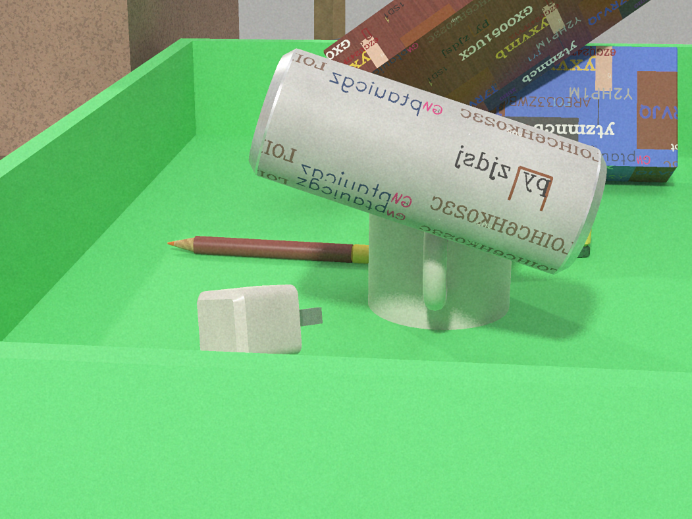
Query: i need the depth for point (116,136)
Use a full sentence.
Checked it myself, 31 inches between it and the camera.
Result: The camera is separated from point (116,136) by 31 inches.
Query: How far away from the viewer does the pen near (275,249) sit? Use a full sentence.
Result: The camera sees the pen near (275,249) at a depth of 28 inches.
